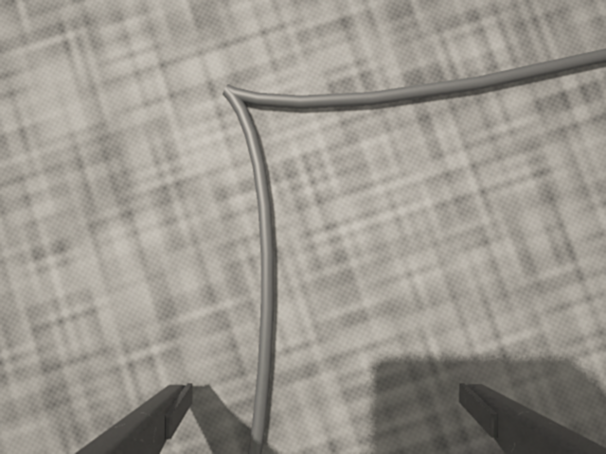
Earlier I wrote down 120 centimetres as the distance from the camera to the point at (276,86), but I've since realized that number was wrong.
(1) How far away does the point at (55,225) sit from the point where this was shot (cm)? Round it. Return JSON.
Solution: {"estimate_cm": 12}
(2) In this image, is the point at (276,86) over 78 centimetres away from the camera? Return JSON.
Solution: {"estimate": false}
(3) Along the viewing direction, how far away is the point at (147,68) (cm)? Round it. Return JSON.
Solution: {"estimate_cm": 12}
